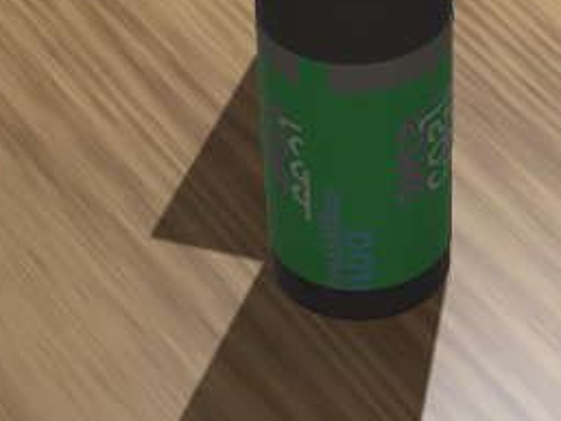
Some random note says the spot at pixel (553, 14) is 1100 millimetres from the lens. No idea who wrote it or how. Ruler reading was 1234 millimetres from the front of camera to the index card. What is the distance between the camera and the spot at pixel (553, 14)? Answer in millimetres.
938 millimetres

